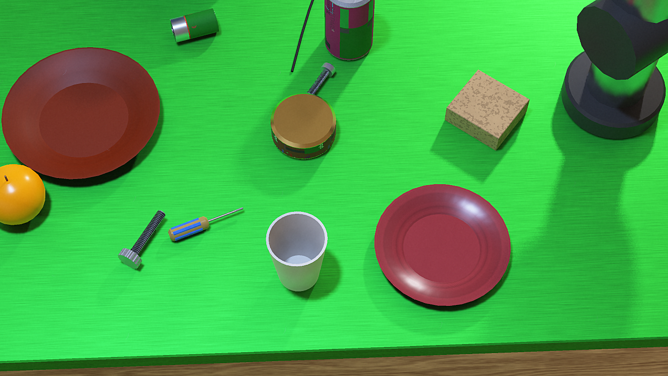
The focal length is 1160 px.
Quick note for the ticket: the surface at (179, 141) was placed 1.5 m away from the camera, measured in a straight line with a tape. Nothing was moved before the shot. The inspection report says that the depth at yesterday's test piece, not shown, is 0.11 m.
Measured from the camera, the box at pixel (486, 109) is 1.49 m away.
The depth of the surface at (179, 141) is 1.5 m.
